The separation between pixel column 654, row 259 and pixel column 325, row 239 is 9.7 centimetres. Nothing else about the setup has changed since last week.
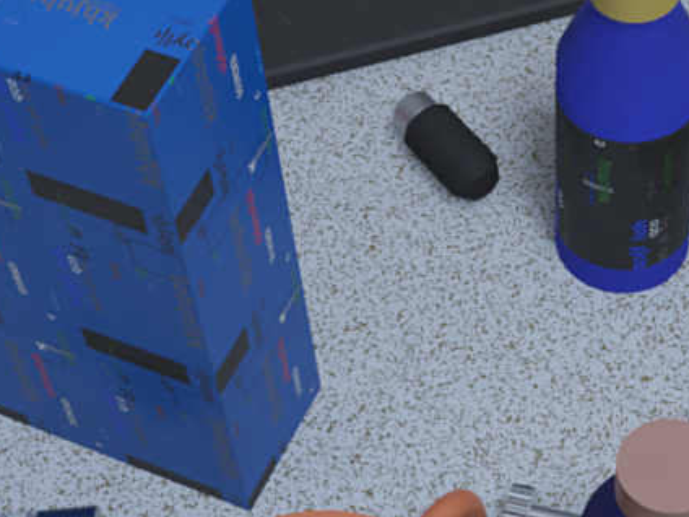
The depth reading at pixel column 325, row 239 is 56.6 centimetres.
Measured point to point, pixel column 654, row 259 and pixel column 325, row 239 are 9.7 centimetres apart.
